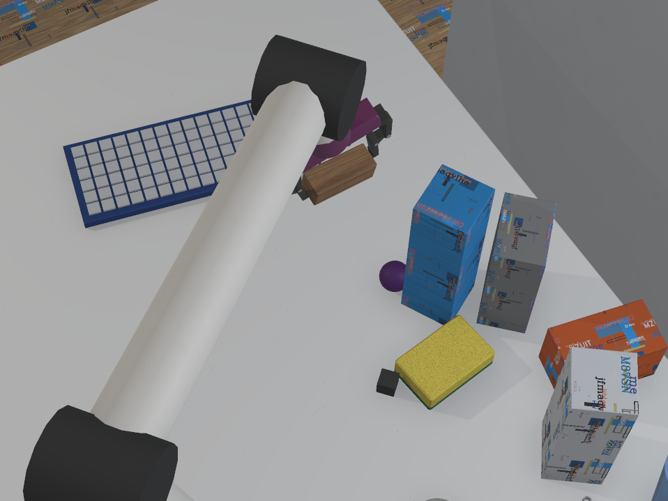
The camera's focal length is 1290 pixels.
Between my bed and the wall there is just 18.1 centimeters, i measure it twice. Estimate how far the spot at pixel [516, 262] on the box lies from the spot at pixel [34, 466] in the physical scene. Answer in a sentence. Taking depth into account, the spot at pixel [516, 262] on the box and the spot at pixel [34, 466] are 75.9 centimeters apart.
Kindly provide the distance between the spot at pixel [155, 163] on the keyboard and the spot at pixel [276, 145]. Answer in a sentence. The spot at pixel [155, 163] on the keyboard and the spot at pixel [276, 145] are 70.8 centimeters apart.
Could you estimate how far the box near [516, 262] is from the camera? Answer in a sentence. The distance from the camera to the box near [516, 262] is 147.4 centimeters.
